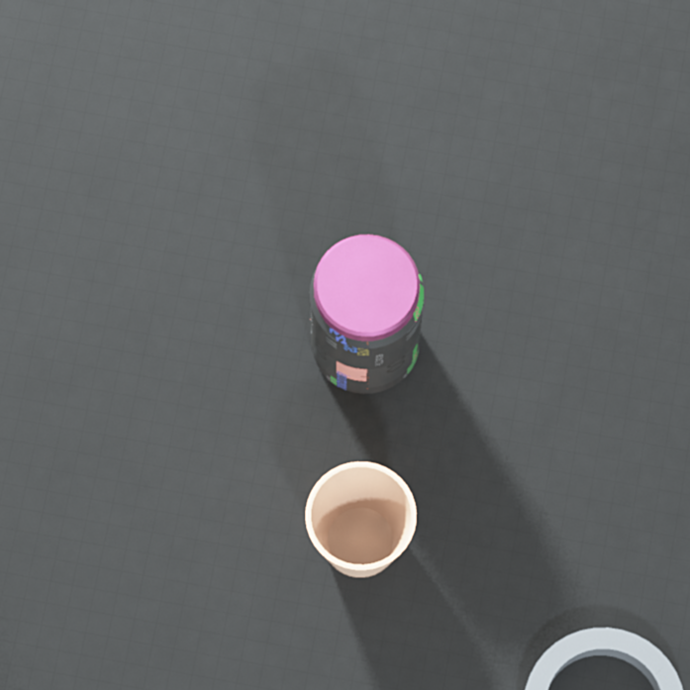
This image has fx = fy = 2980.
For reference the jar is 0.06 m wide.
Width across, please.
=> 0.06 m
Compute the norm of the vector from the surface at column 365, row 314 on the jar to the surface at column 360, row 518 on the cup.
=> ~0.14 m
